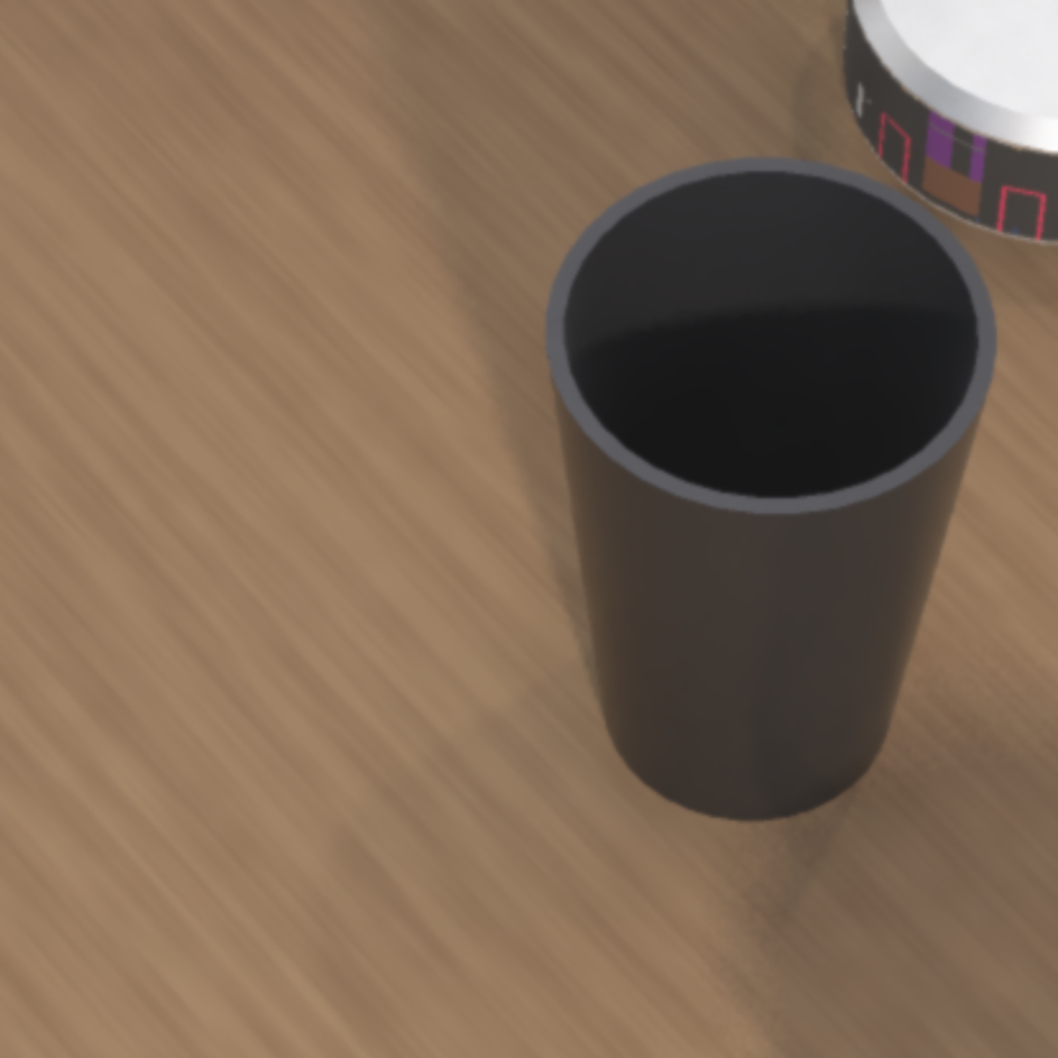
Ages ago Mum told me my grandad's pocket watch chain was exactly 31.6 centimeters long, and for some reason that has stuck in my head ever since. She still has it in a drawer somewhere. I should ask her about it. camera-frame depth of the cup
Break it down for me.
Real span ~ 6.7 cm
Opposite edges: (560, 428), (943, 541)
Span in the image = sqrt((943 - 560)**2 + (541 - 428)**2) = 399 px
Focal length ~ 5670 px
Distance = focal length * real span / span in the image = 5670 * 6.7 / 399 = 95.2 cm
